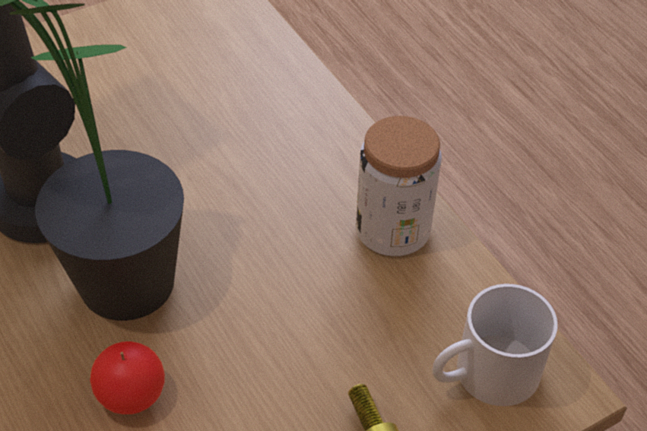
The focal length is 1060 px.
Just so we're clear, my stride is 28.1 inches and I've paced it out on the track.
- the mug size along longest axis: 4.5 inches
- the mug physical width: 3.2 inches
